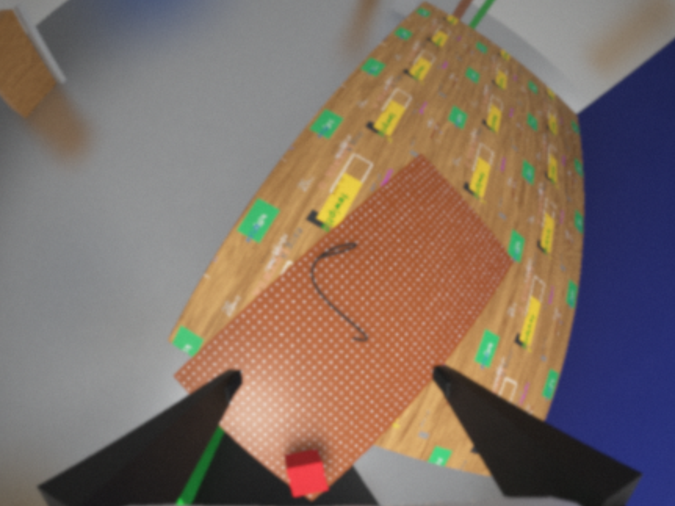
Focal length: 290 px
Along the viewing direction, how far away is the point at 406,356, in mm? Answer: 416 millimeters.
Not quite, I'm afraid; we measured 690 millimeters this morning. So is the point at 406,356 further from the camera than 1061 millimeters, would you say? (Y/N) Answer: N.
